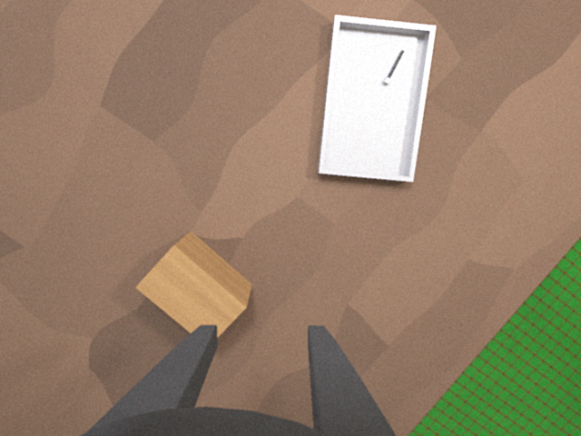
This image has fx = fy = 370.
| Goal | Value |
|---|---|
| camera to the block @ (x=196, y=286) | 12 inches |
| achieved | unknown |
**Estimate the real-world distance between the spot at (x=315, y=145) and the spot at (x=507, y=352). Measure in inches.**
About 40.5 inches apart.

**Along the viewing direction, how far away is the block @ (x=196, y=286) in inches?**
It's 9 inches away.

